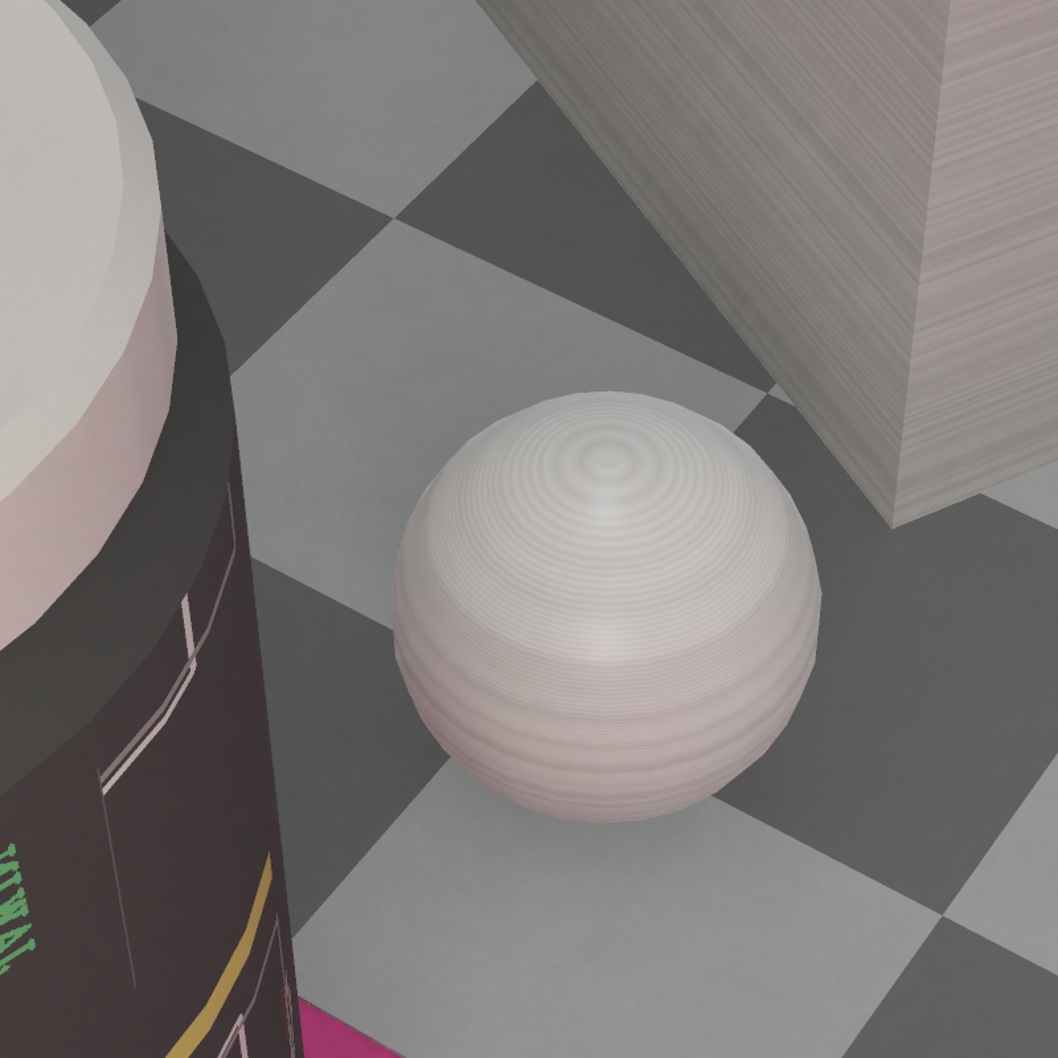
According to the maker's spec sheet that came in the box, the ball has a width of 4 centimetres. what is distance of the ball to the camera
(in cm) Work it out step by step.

Actual size = 4.0 cm (your figure)
Opposite edges: (413, 511), (796, 703)
Size in the image = √((796 - 413)² + (703 - 511)²) = 428 px
Focal length ≈ 3290 px
Depth = focal length × actual size / size in the image = 3290 × 4.0 / 428 = 30.7 cm
